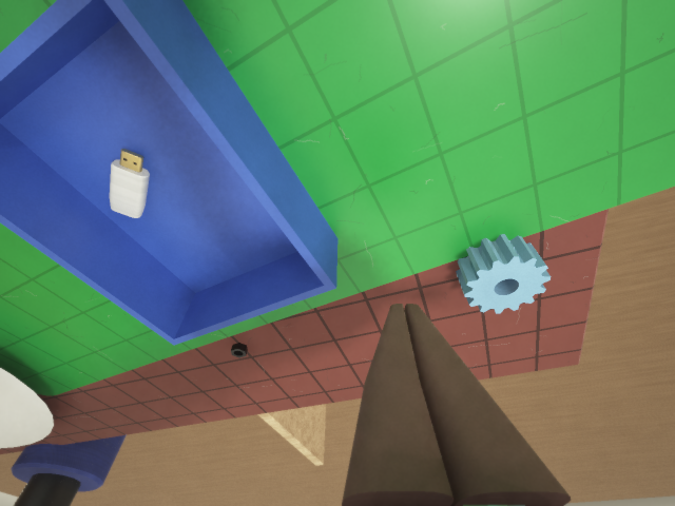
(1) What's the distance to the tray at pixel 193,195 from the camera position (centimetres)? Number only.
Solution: 14.6
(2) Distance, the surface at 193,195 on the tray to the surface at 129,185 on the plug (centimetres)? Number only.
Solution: 2.5
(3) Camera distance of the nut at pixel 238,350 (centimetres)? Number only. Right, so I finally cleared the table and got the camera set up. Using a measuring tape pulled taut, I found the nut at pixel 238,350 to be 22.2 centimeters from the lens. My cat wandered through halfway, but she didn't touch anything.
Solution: 22.2
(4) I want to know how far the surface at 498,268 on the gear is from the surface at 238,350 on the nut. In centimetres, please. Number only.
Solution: 16.8
